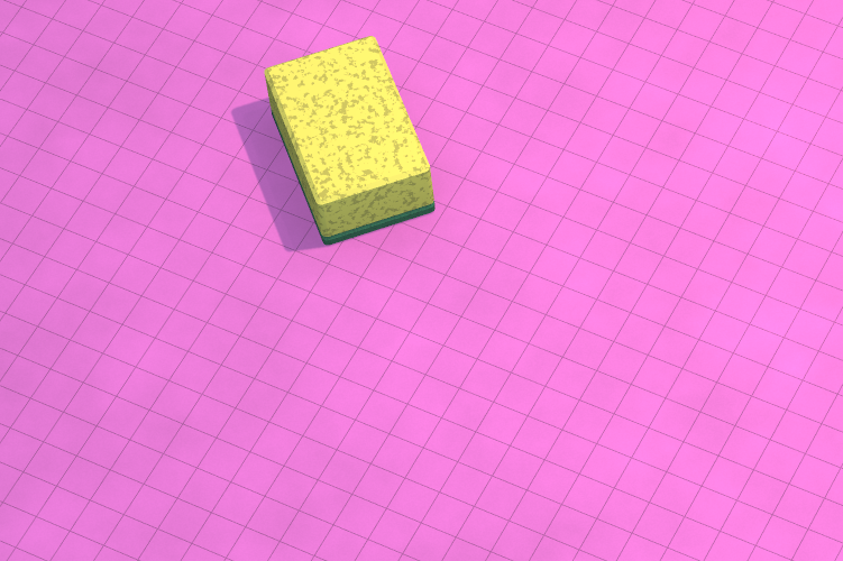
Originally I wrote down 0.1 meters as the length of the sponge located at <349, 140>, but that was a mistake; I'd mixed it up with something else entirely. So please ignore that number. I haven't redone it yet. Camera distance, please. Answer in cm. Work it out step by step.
True size ~ 9.2 cm
Endpoints: (316, 53), (385, 227)
Apparent size = sqrt((385 - 316)**2 + (227 - 53)**2) = 187 px
Focal length ~ 3920 px
Distance = focal length * true size / apparent size = 3920 * 9.2 / 187 = 192.9 cm
